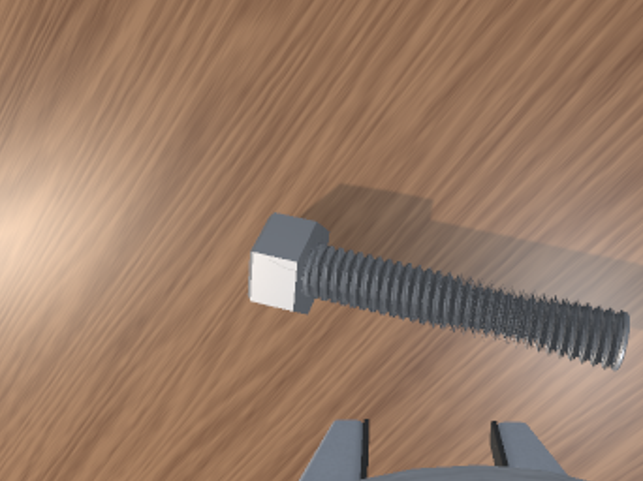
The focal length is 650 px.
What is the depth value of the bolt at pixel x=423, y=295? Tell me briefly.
Around 16.7 centimeters.
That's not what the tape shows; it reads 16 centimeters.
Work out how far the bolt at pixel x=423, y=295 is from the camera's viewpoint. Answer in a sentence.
That's 16 centimeters.
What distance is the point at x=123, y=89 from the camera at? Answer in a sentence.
It's 19.1 centimeters away.
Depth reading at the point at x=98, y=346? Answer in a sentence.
The camera is 22.8 centimeters from the point at x=98, y=346.
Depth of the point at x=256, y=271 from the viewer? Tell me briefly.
16.8 centimeters.
